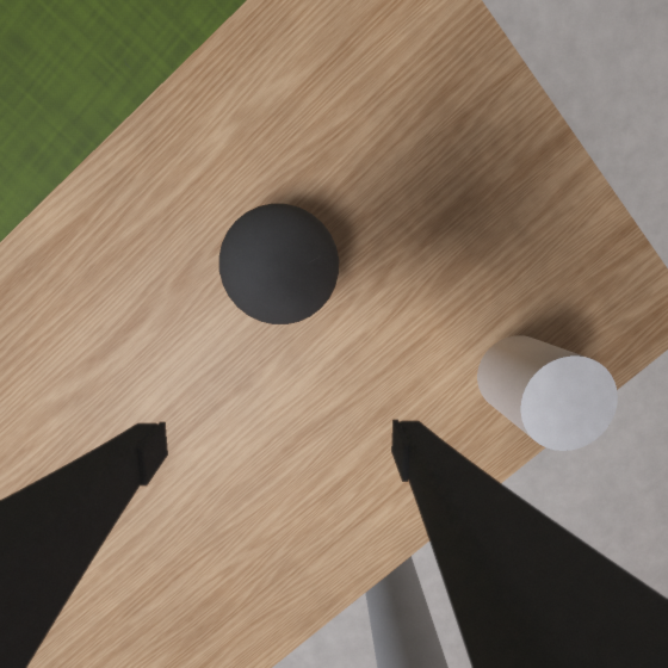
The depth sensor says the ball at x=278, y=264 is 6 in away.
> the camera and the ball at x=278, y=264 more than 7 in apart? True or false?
False
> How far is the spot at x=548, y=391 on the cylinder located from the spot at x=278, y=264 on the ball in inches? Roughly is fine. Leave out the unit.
5
